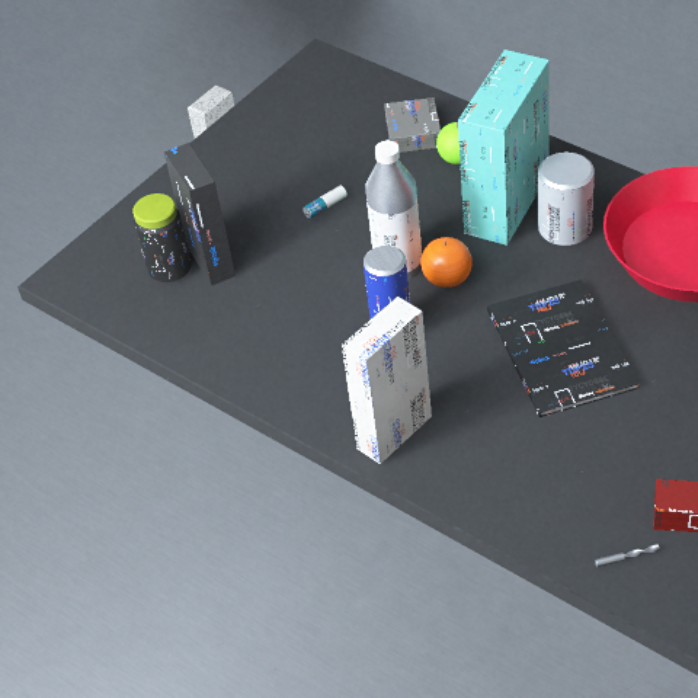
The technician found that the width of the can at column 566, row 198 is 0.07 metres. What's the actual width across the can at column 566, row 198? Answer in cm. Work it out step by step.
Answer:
Physical size = 7.0 cm (given)
Answer: 7.0 cm
